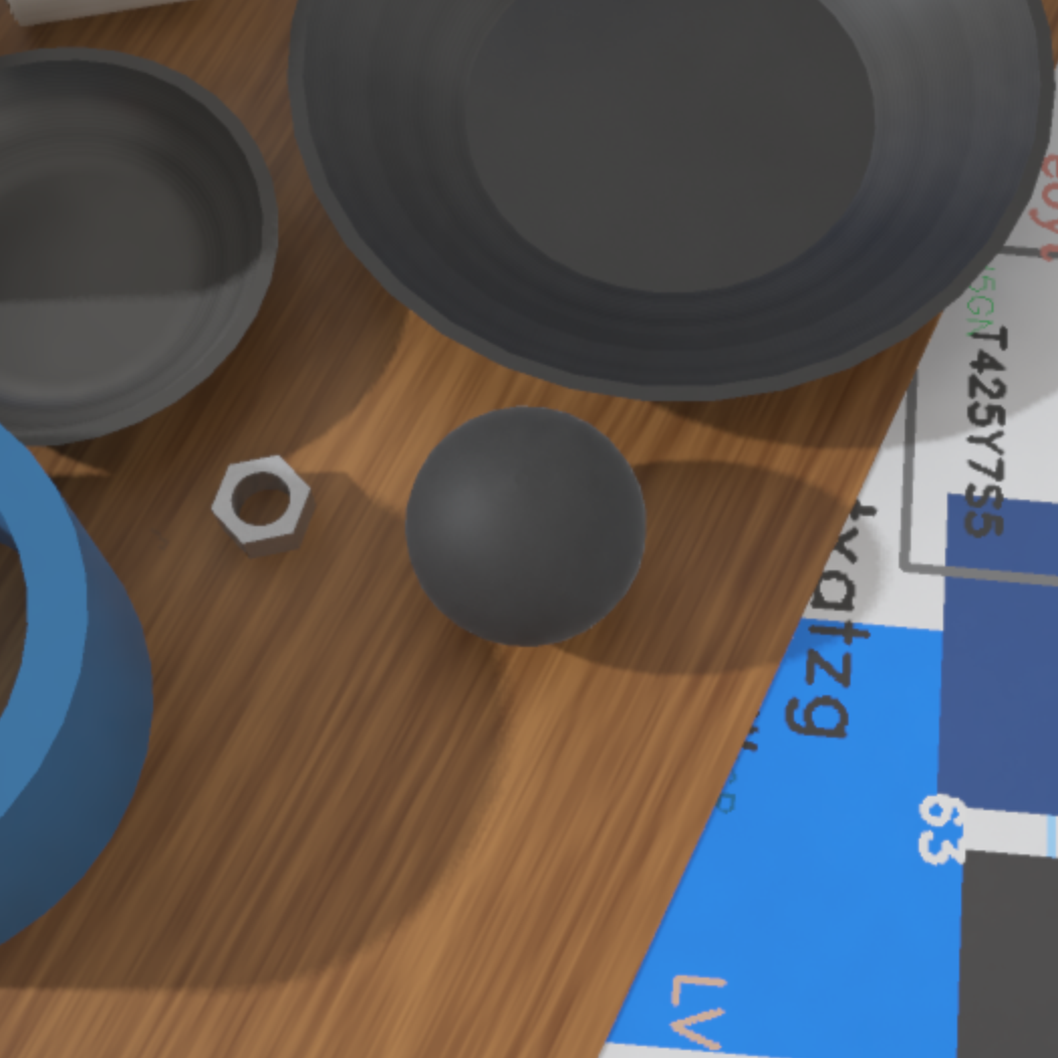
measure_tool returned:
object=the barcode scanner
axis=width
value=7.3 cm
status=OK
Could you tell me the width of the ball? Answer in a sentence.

In reality, the ball is 4.1 cm wide.

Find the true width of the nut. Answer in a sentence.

For the nut, the width is 2 cm.

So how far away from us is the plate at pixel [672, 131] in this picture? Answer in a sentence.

Measured from the camera, the plate at pixel [672, 131] is 40.1 cm away.

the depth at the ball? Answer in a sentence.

The ball has a depth from the camera of 32.8 cm.

